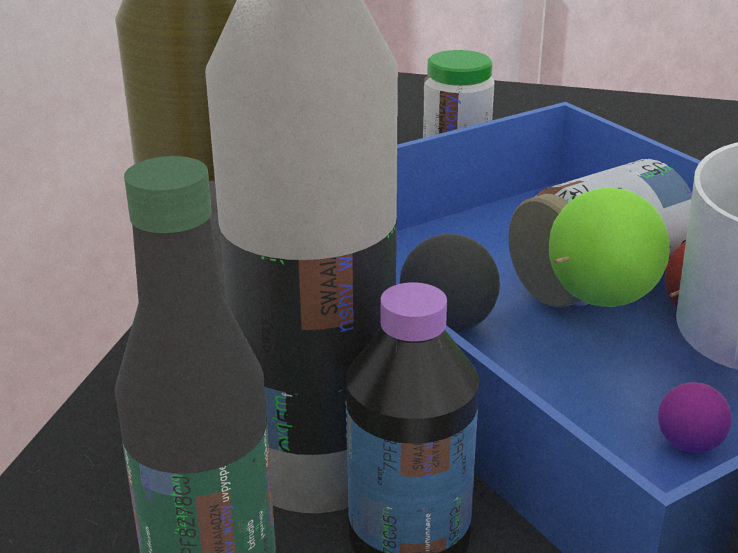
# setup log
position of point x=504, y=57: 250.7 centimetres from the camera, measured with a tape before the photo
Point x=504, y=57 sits 250.7 centimetres from the camera.
